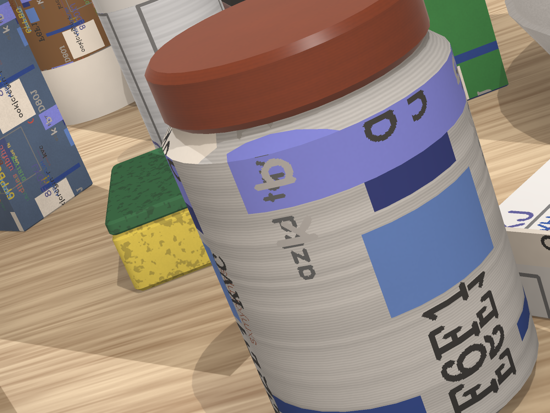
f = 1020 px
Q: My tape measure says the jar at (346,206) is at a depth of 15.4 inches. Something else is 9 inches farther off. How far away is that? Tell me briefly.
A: It works out to 24.4 inches.
